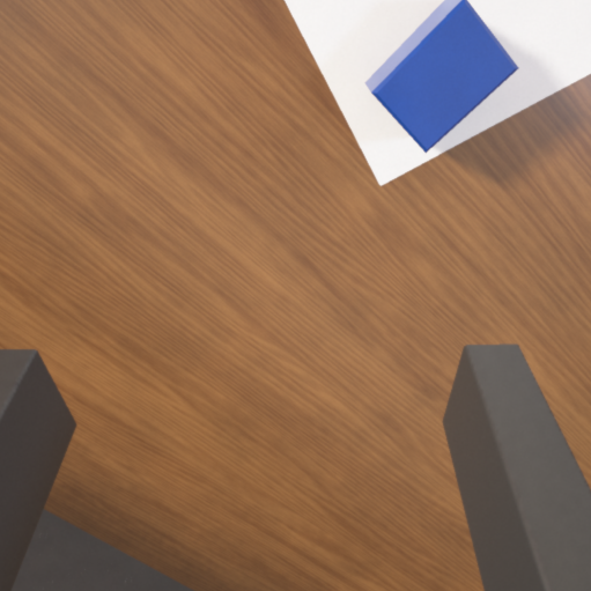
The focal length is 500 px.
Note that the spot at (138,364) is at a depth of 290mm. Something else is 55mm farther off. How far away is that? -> 345mm.
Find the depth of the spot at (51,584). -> ~329mm.
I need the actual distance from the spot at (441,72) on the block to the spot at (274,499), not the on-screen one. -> ~281mm.
